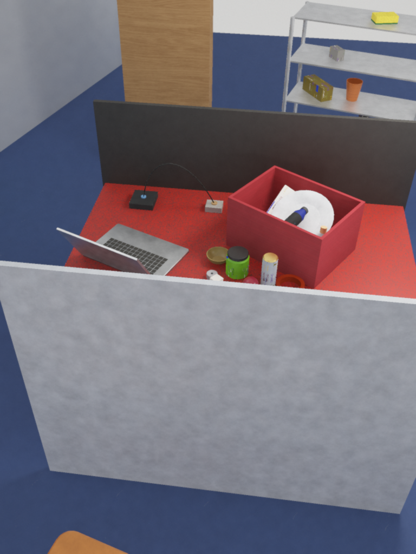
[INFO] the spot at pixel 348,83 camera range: 3.26 m
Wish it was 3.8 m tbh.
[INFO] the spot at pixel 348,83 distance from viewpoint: 3.26 m
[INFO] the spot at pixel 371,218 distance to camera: 2.49 m
